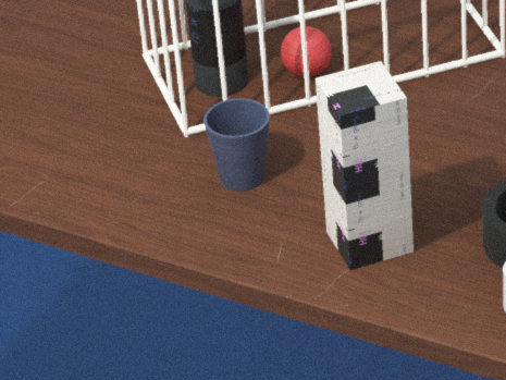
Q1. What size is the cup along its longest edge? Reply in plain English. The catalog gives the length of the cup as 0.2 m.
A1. 0.2 m end to end.

